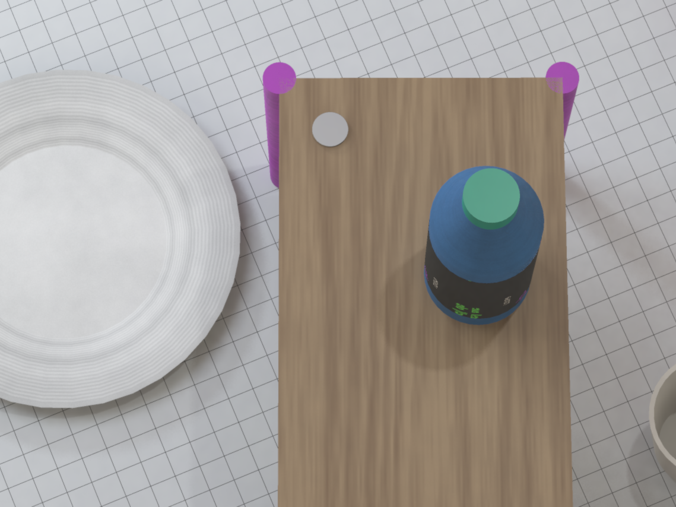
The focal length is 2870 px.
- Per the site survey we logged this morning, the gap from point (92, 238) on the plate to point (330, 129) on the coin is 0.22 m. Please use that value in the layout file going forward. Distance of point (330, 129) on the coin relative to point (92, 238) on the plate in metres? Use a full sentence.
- Measured point to point, point (92, 238) on the plate and point (330, 129) on the coin are 0.22 m apart.
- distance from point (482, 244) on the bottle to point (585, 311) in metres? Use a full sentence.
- Measured point to point, point (482, 244) on the bottle and point (585, 311) are 0.3 m apart.
